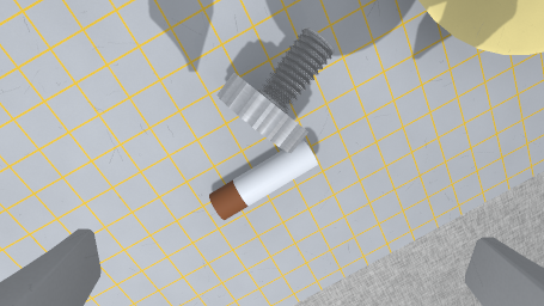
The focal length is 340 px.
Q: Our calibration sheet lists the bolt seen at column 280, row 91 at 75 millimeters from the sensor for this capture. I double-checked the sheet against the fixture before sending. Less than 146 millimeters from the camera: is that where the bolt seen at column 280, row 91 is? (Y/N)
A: Y
